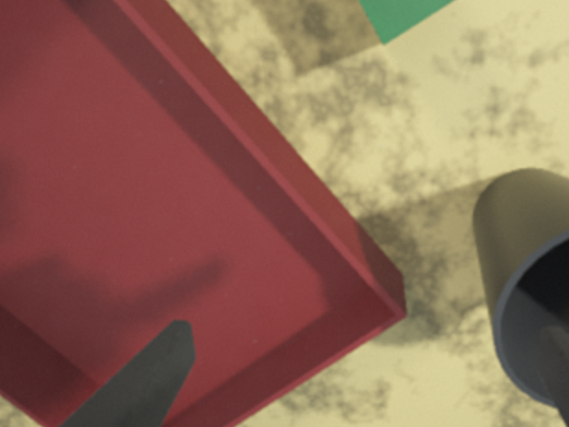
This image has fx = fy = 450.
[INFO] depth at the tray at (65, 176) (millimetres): 289
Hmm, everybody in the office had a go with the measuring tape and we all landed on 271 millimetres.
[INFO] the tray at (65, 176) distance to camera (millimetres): 271
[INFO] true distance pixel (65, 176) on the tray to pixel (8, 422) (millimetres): 202
